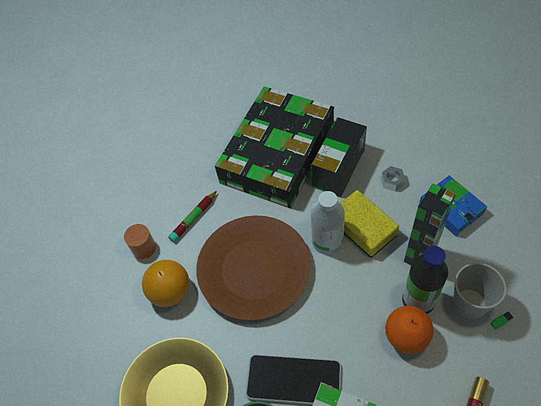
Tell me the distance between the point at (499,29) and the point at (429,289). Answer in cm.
about 71.7 centimetres
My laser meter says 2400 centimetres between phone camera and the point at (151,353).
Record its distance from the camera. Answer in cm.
About 91.5 centimetres, going by the photo. Is 2400 centimetres a typo?
